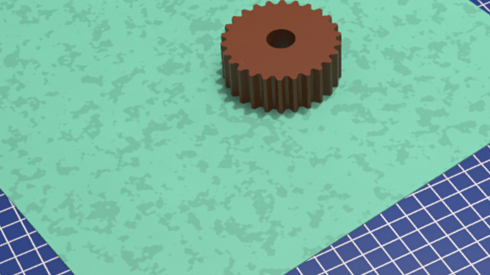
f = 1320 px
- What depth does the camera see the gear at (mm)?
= 656
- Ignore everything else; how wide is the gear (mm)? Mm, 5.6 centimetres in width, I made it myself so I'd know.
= 56
